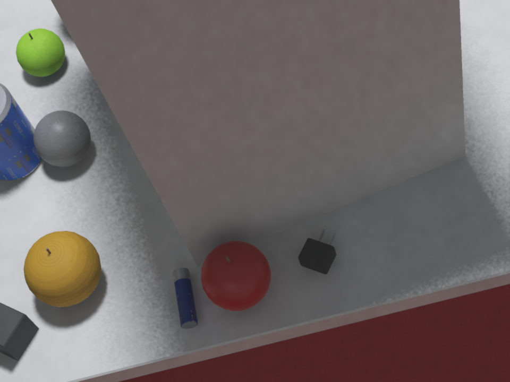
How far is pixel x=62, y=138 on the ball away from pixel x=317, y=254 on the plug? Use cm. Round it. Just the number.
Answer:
33
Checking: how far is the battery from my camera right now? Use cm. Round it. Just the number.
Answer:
109
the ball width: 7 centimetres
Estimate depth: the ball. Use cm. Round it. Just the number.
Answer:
127
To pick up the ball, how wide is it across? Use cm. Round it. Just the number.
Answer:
7
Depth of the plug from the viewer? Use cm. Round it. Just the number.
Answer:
116
